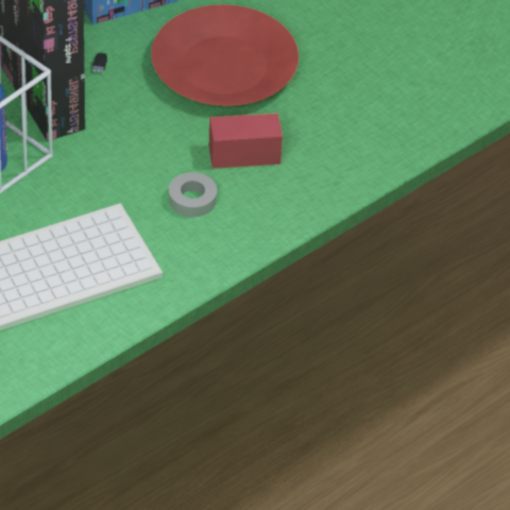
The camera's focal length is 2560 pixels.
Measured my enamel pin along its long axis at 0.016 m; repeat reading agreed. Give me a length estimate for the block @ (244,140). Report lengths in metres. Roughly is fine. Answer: 0.1
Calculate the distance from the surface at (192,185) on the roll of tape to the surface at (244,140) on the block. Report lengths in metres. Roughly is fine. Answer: 0.1
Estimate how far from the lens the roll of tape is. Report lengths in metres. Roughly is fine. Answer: 3.3
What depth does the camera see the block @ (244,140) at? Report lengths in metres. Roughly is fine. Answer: 3.3
